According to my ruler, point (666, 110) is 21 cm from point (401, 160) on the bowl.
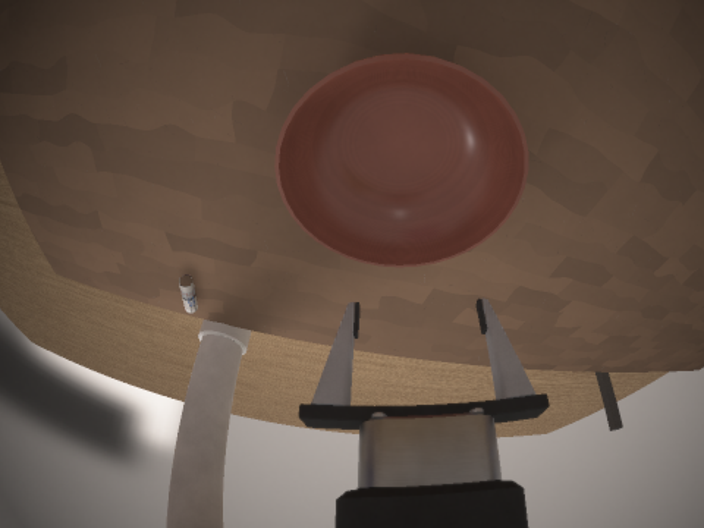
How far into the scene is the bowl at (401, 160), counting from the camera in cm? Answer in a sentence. The range from the camera to the bowl at (401, 160) is 21.1 cm.
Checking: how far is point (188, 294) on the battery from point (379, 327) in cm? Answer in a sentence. Point (188, 294) on the battery and point (379, 327) are 22.2 cm apart.
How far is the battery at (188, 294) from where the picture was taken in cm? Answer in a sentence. The battery at (188, 294) is at a depth of 33.4 cm.
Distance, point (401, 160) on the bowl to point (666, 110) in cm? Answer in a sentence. The direct distance between point (401, 160) on the bowl and point (666, 110) works out to 21 cm.
